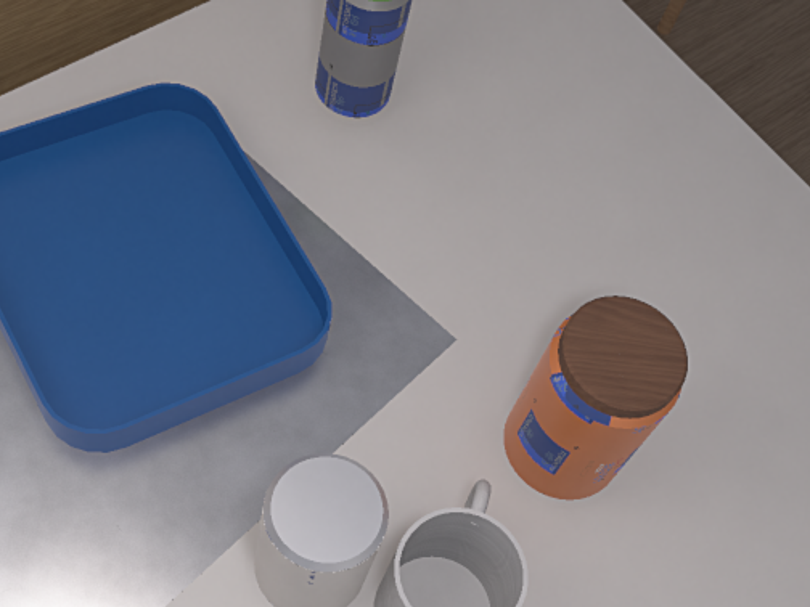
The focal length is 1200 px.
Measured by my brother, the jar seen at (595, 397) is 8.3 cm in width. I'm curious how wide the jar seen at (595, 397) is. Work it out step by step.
Actual size ≈ 8.3 cm (from the question)
So the width is 8.3 cm.
